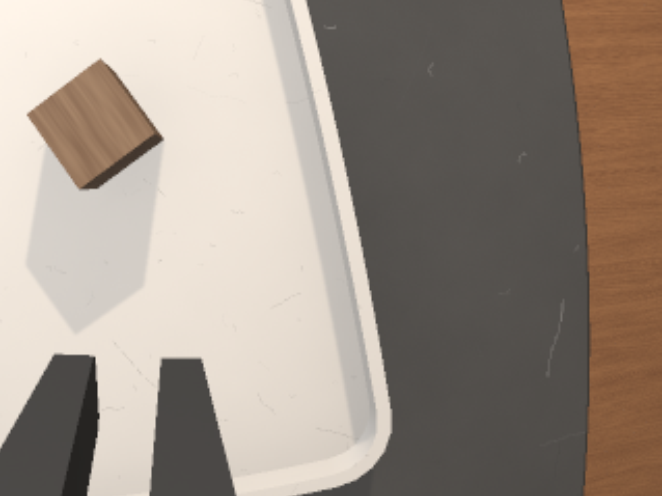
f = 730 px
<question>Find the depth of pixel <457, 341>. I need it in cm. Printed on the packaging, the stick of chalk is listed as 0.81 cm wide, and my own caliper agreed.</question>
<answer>25 centimeters</answer>
